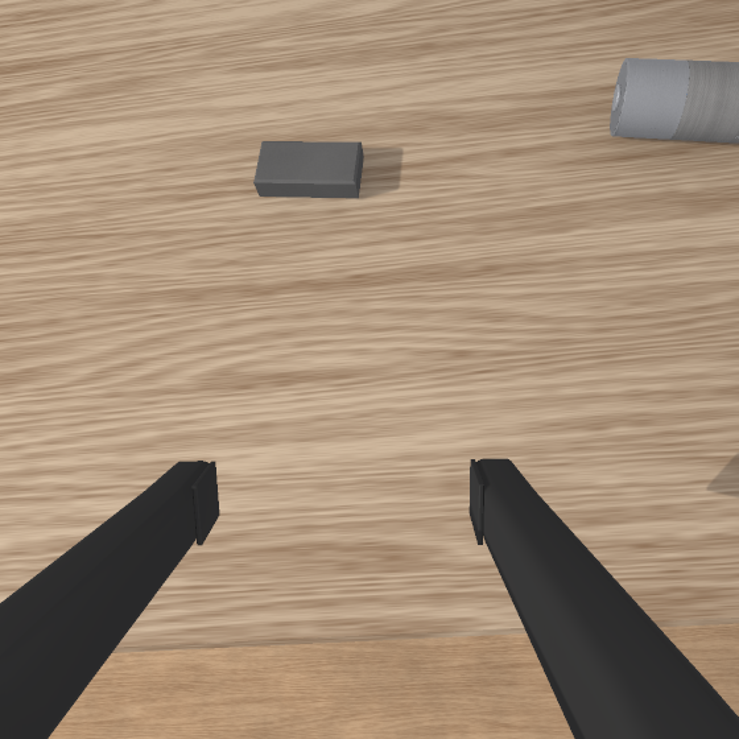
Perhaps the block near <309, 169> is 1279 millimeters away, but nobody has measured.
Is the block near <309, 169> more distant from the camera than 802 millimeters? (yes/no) No
